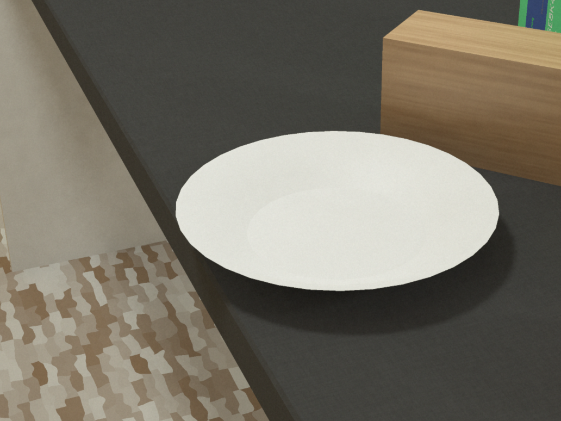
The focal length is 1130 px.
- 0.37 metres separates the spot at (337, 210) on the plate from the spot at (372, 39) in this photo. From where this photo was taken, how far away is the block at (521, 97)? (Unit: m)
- 0.876 metres
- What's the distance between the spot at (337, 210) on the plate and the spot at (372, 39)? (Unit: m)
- 0.37 metres
